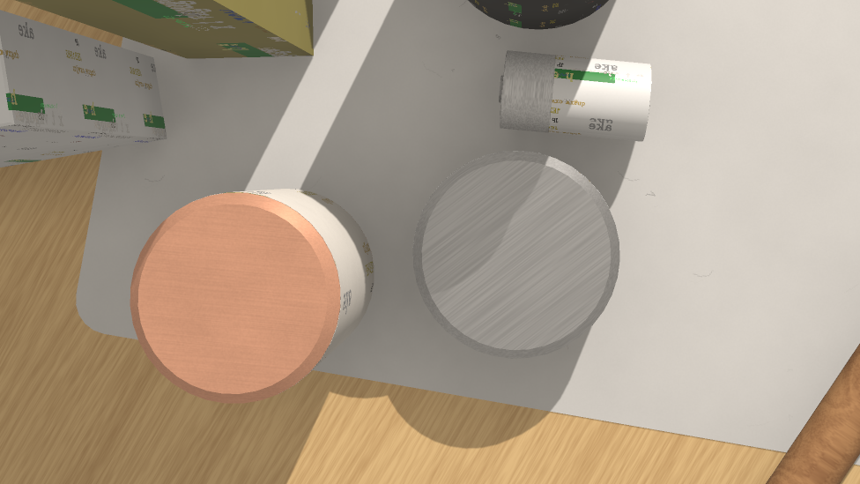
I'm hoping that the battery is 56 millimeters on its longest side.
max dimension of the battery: 61 millimeters
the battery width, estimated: 32 millimeters
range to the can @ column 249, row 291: 448 millimeters
